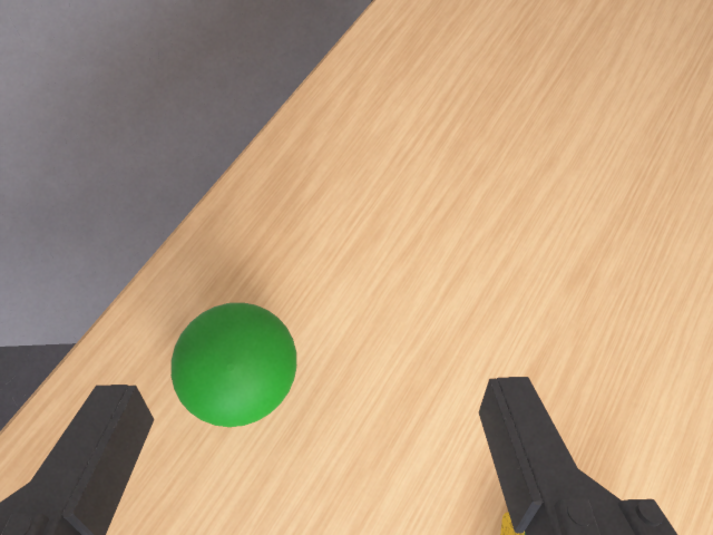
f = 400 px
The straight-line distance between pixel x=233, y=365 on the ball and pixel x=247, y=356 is 7 mm.
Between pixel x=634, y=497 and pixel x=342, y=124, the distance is 298 mm.
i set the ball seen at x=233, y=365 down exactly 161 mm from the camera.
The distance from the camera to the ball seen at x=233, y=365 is 161 mm.
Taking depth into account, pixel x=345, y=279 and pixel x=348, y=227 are 31 mm apart.
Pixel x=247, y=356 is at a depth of 164 mm.
